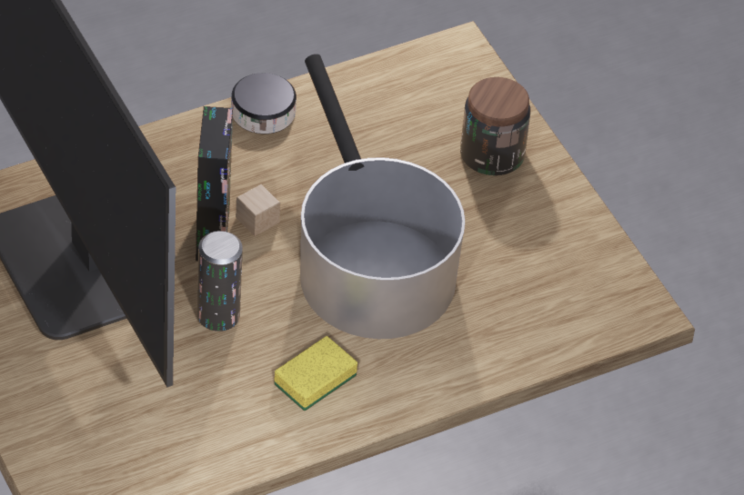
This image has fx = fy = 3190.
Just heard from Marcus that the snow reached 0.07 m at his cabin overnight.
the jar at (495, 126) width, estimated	0.08 m
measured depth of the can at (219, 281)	3.84 m
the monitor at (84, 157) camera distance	3.79 m
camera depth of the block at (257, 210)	4 m
